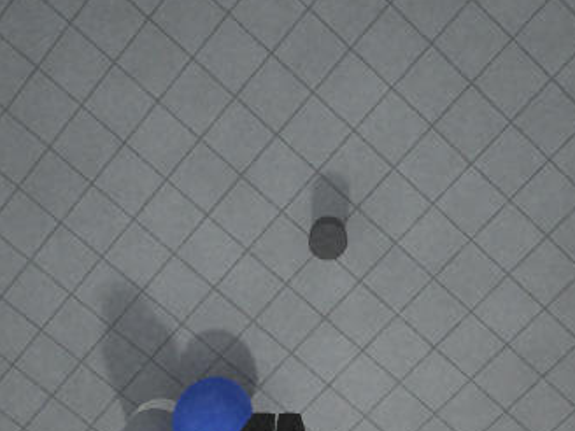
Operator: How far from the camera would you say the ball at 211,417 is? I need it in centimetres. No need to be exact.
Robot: 31 cm
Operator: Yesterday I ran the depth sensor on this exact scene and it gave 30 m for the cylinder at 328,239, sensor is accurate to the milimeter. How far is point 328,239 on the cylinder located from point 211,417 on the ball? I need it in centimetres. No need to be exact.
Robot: 14 cm
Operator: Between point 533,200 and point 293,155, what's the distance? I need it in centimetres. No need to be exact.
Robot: 17 cm
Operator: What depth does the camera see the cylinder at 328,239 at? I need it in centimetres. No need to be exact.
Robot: It looks closer to 30 cm, so I'd double-check that 30 m.
